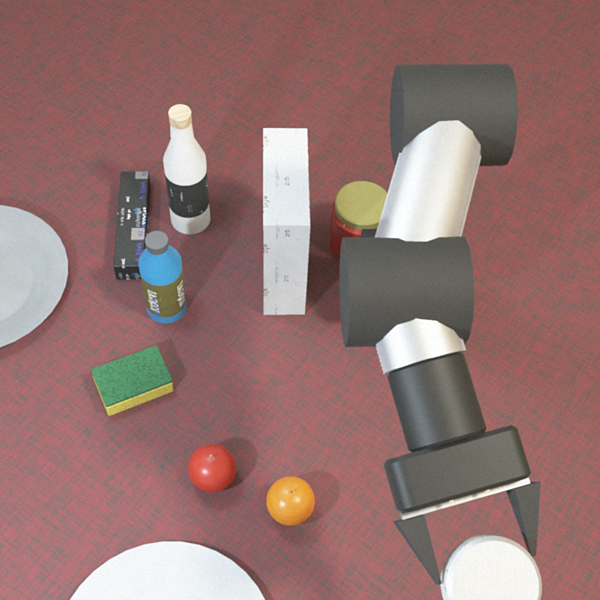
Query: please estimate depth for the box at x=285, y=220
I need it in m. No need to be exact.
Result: 1.3 metres.
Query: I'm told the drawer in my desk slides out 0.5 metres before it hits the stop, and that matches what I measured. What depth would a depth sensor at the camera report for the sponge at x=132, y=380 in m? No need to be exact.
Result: 1.3 metres.
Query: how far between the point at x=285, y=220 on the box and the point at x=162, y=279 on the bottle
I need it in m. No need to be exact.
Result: 0.2 metres.
